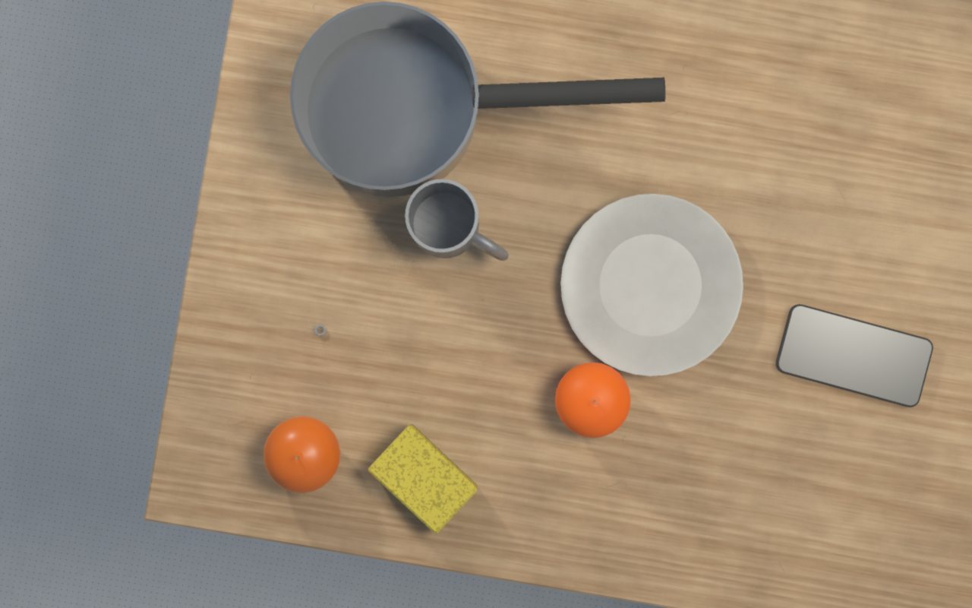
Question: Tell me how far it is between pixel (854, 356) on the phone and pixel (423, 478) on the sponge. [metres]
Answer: Roughly 0.43 m

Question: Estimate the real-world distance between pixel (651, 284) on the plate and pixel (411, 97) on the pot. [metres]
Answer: Roughly 0.29 m

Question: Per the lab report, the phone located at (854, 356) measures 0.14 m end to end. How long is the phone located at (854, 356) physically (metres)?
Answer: 0.14 m

